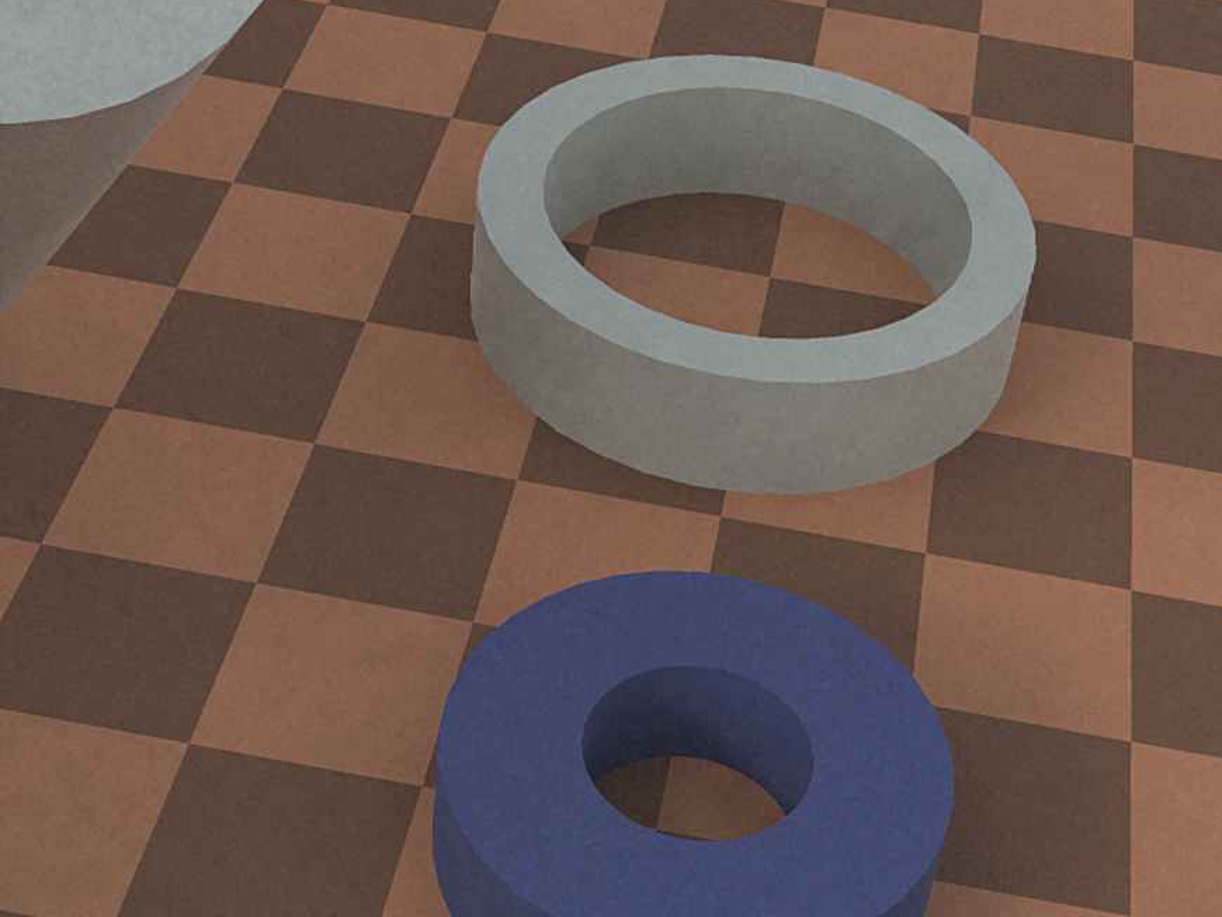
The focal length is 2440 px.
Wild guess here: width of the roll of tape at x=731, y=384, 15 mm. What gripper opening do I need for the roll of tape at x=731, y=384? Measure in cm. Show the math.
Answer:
Distance ≈ 41.4 cm
Edges: (475, 235), (1022, 313)
Span in pixels = √((1022 − 475)² + (313 − 235)²) = 553 px
Real span = distance × span in pixels / focal length = 41.4 × 553 / 2440 = 9.4 cm
